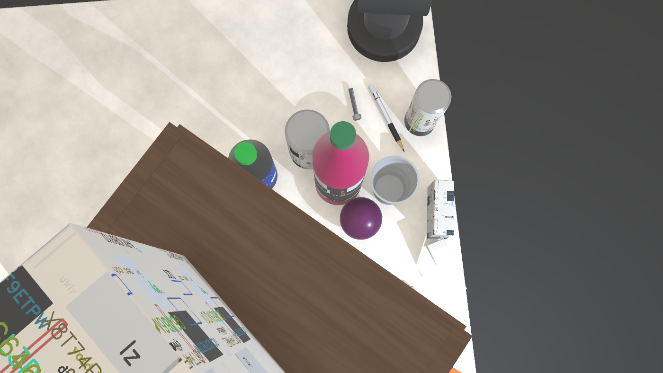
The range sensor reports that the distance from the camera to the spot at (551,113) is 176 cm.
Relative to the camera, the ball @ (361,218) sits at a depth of 87 cm.
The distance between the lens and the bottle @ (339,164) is 73 cm.
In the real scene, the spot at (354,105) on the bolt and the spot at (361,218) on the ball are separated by 20 cm, point to point.
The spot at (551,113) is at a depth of 176 cm.
